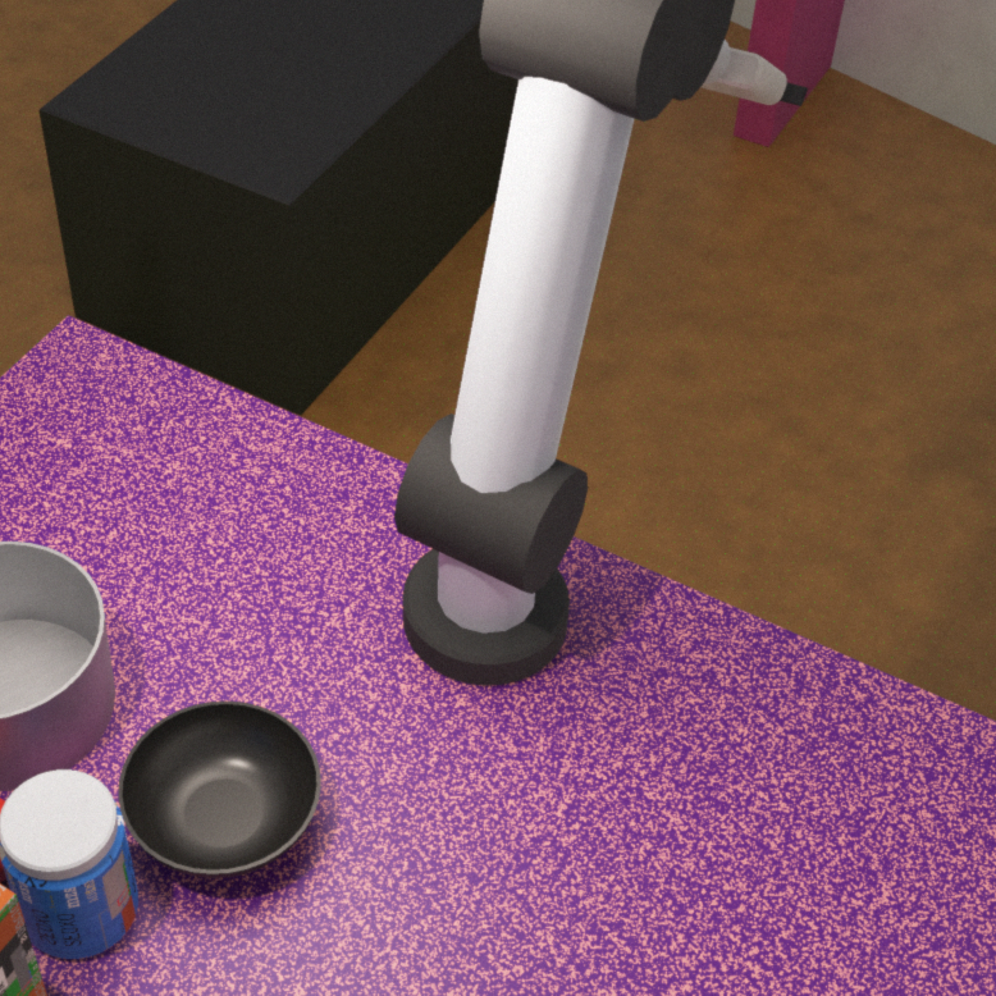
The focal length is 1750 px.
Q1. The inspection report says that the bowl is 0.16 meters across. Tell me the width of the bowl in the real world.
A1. 0.16 meters

